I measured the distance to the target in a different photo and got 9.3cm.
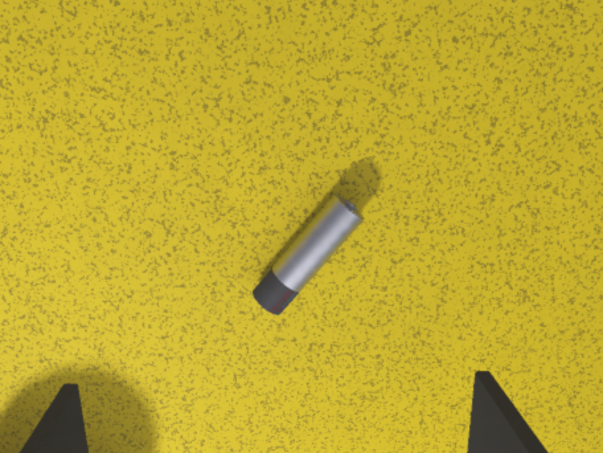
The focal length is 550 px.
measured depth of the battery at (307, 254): 20cm
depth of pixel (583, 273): 22.4cm
